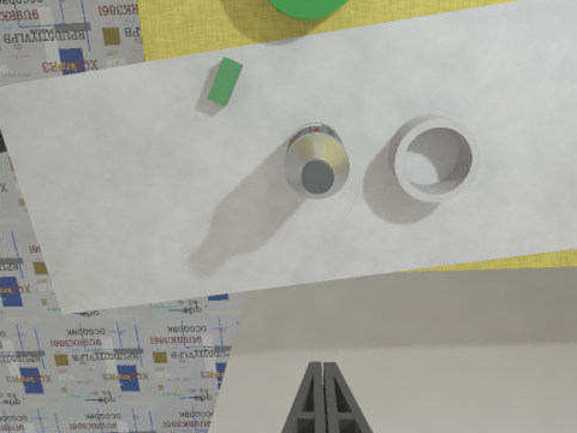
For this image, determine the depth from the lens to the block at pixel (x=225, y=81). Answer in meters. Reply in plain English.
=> Estimated at 0.533 metres.
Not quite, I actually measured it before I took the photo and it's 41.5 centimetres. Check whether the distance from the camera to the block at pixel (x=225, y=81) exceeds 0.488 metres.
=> No.
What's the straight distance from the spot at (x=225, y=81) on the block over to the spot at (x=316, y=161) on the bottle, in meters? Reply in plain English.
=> It comes to 0.137 metres.
